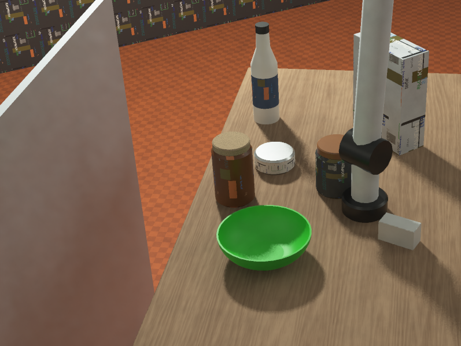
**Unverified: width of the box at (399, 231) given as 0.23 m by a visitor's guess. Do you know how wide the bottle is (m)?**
0.06 m

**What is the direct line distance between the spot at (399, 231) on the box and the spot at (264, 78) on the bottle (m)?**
0.53 m

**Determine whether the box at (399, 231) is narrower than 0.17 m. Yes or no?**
yes

